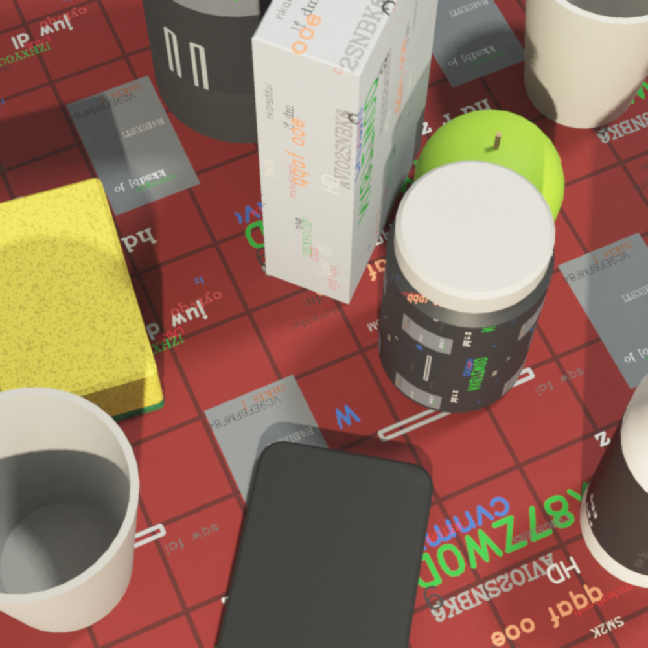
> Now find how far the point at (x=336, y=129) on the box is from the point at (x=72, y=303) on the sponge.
It comes to 14.7cm.
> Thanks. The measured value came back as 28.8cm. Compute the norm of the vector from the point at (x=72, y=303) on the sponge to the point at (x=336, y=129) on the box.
28.8cm, going by the figure you gave.
